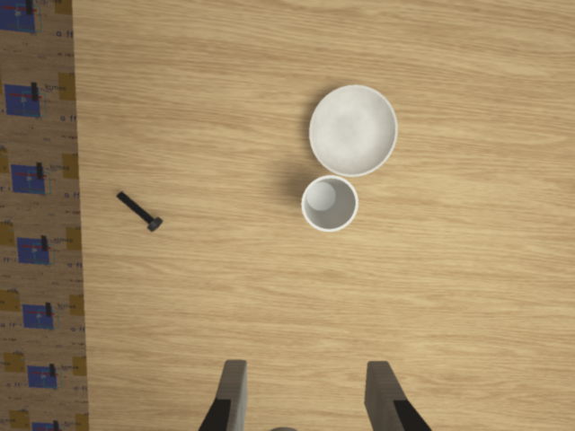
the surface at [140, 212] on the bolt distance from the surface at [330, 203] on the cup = 27.4 centimetres.
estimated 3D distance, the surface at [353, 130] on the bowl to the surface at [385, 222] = 14.5 centimetres.
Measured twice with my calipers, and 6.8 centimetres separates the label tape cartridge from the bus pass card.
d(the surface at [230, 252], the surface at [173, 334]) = 16.6 centimetres.
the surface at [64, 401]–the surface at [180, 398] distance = 143.8 centimetres.
